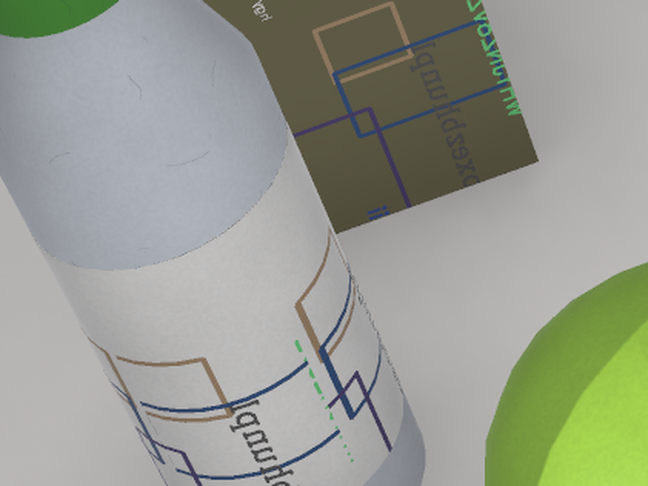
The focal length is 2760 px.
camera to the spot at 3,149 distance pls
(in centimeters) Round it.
46

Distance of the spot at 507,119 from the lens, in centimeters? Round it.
56

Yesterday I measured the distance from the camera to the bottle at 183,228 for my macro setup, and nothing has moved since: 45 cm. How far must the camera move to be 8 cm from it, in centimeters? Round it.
37

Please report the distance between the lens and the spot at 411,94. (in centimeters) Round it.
55

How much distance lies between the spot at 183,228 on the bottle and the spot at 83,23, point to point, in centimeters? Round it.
4

